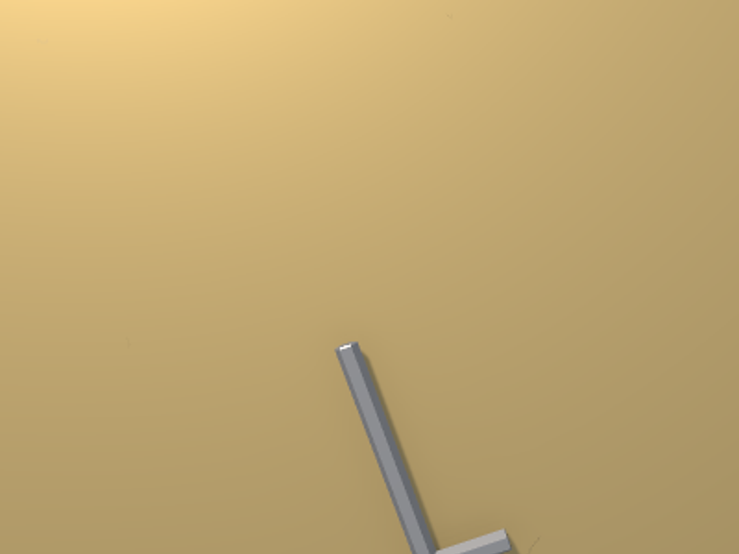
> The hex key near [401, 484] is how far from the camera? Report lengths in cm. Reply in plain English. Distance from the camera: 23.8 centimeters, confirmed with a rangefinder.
That's 23.8 centimeters.
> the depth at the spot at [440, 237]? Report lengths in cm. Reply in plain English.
It's 23.6 centimeters away.
